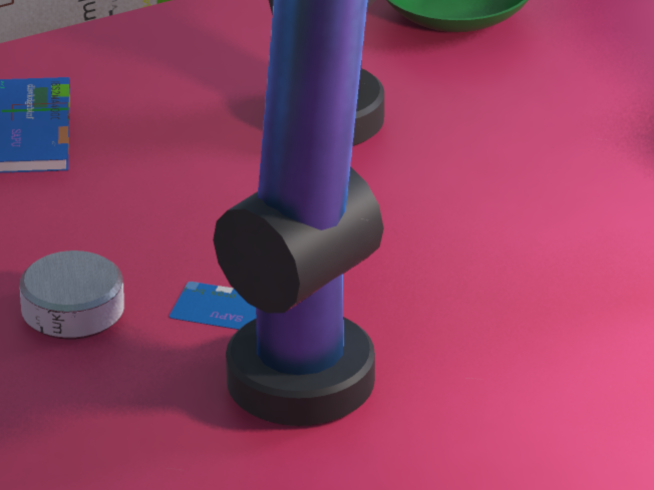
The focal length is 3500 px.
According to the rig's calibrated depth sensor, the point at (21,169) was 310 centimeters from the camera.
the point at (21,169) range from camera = 310 centimeters.
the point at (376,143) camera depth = 313 centimeters.
